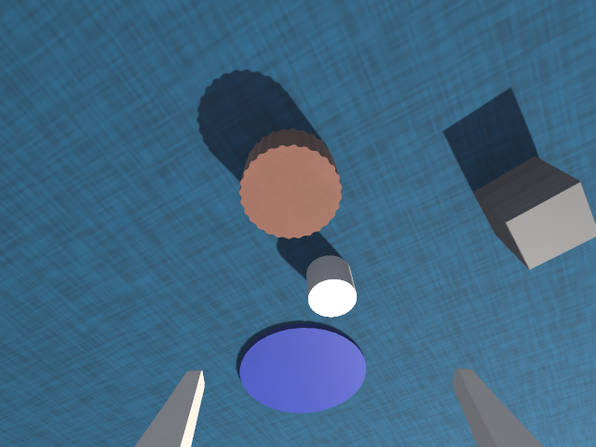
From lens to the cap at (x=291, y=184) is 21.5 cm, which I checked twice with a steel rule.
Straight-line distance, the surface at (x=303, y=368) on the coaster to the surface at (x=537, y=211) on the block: 23.2 cm.
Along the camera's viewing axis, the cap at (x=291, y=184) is 21.5 cm out.
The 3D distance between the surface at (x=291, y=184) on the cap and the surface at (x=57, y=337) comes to 26.2 cm.
